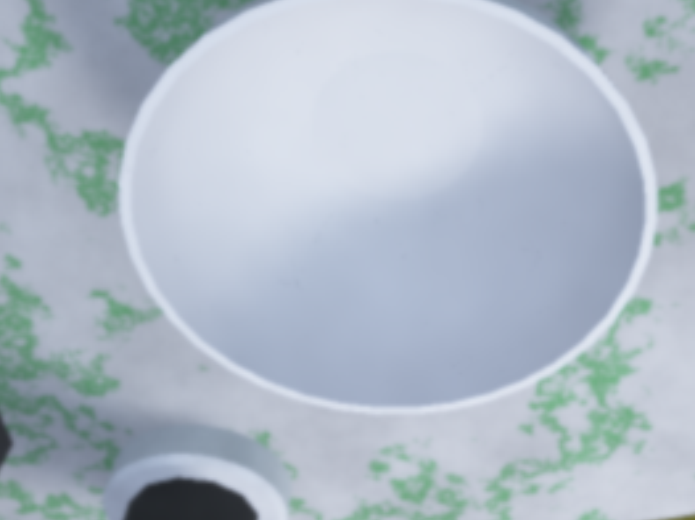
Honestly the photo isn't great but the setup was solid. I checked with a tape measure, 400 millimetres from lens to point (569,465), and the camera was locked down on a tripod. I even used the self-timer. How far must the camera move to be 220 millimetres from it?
180 millimetres.
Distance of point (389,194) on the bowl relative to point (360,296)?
About 40 millimetres.
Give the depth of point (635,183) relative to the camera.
About 223 millimetres.
